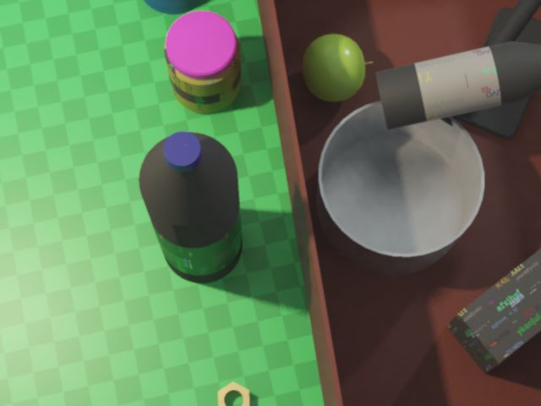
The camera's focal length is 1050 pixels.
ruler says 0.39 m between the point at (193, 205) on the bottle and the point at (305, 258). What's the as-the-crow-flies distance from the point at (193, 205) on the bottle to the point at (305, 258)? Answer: 0.39 m.
